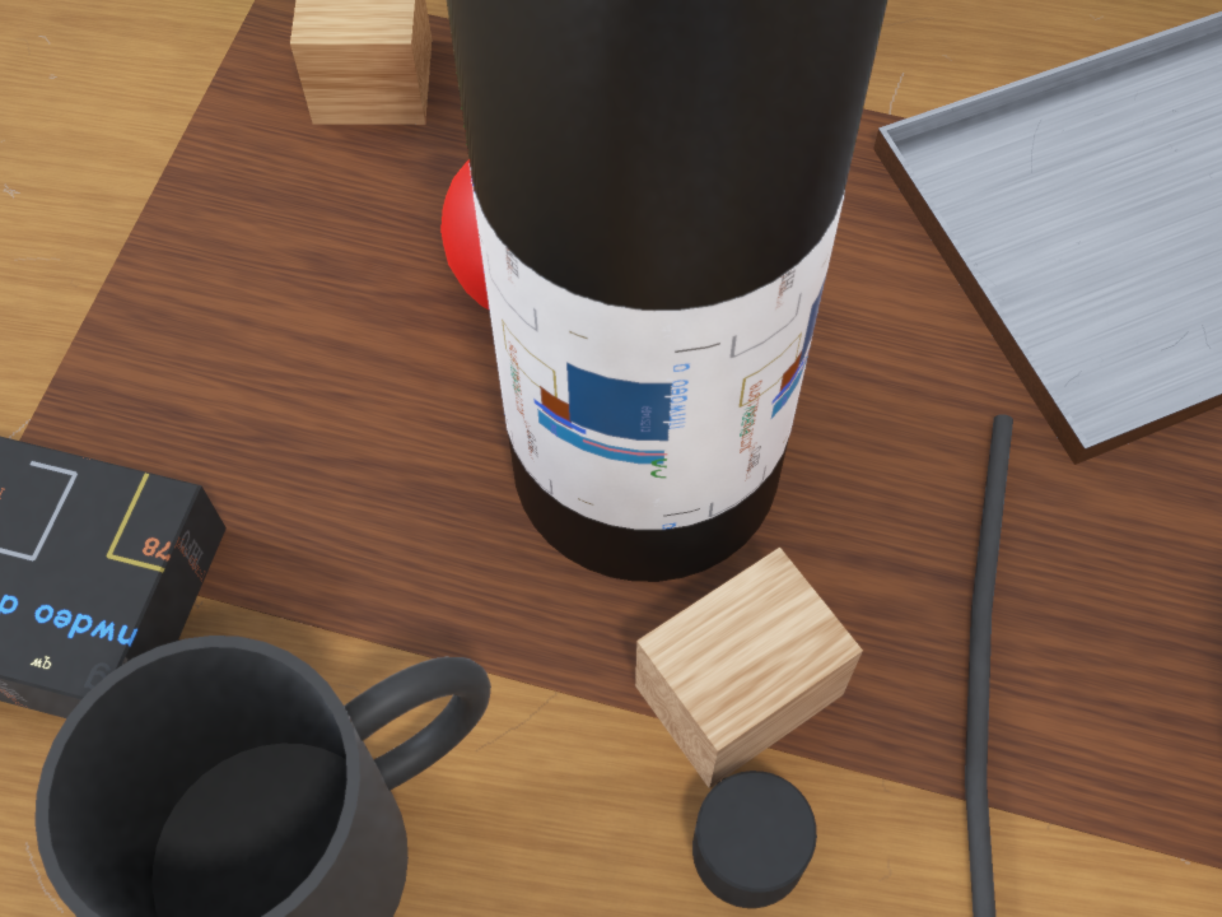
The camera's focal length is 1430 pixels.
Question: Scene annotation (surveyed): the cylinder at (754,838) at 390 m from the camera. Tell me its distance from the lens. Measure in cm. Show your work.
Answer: 390 m can't be right, so I'll go by the picture.
True size ≈ 3.2 cm
Edges: (699, 812), (806, 866)
Apparent size = √((806 - 699)² + (866 - 812)²) = 120 px
Distance = focal length · true size / apparent size = 1430 · 3.2 / 120 = 38.1 cm
